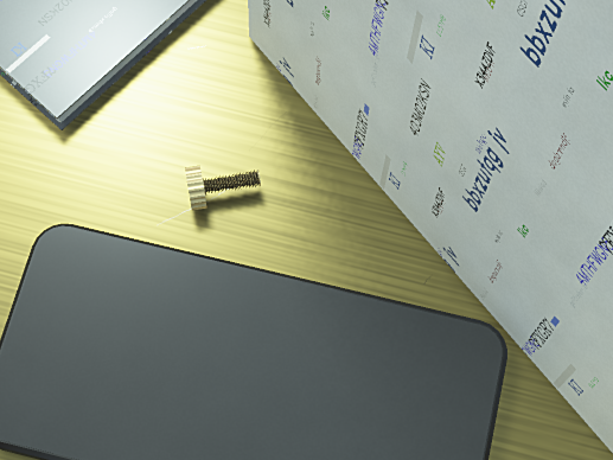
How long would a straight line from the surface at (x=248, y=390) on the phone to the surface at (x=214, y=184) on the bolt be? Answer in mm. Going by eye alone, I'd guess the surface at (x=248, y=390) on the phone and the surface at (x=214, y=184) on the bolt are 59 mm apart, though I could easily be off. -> 70 mm
